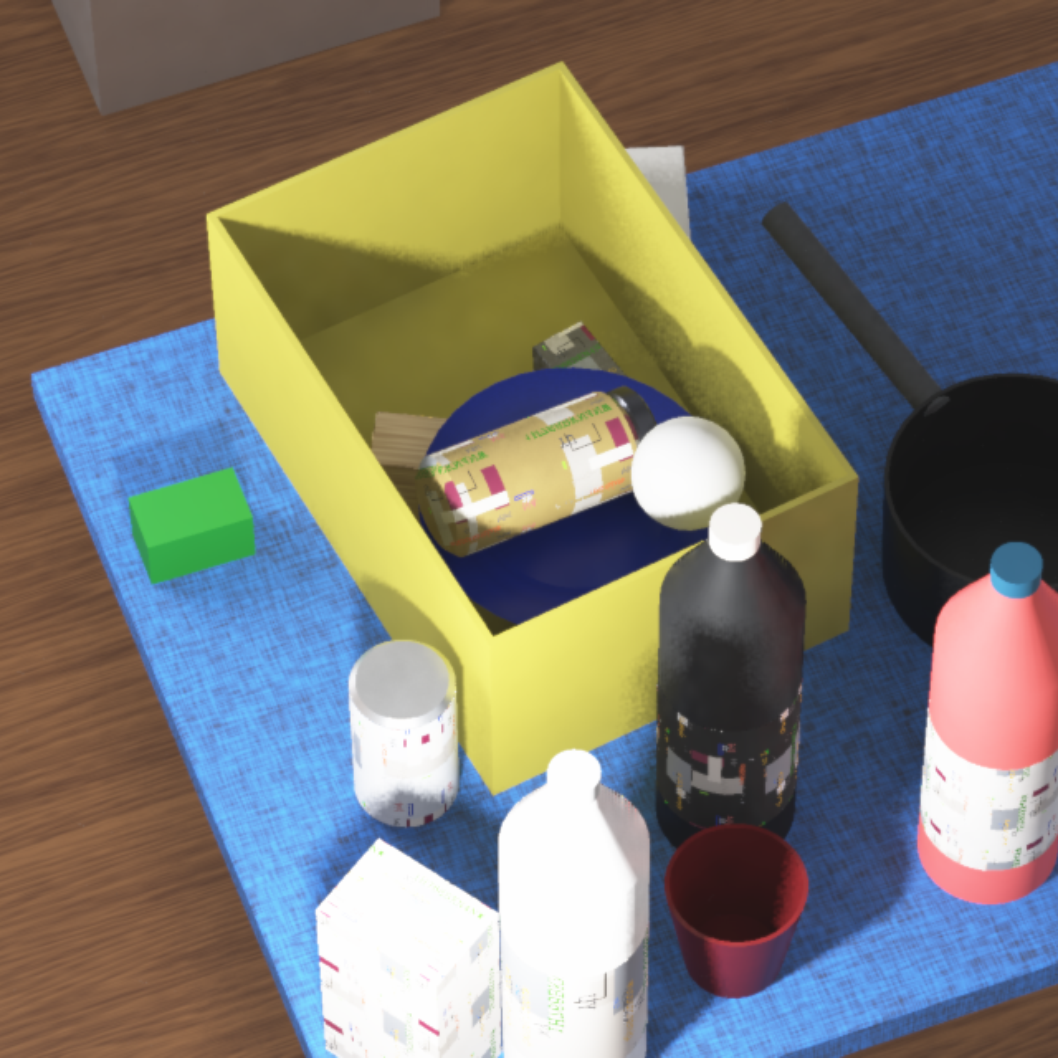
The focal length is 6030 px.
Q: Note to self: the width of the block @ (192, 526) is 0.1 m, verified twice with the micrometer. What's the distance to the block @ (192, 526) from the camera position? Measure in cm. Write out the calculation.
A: Actual size = 10.0 cm (as stated)
Edge pixels: (136, 542), (249, 509)
Size in the image = √((249 − 136)² + (542 − 509)²) = 118 px
Distance from the camera = focal length × actual size ÷ size in the image = 6030 × 10.0 ÷ 118 = 511.0 cm
